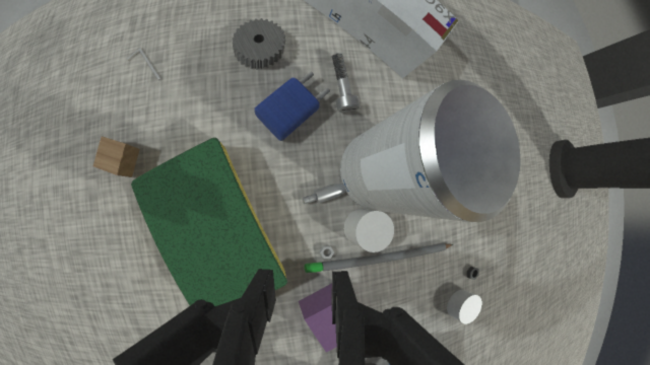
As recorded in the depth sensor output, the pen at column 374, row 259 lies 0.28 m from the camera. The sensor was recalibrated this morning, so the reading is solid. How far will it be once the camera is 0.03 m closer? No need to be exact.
0.25 m
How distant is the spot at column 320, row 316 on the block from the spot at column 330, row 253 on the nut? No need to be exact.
0.07 m
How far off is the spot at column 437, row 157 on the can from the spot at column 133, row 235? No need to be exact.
0.3 m
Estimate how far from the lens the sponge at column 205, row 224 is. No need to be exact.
0.21 m
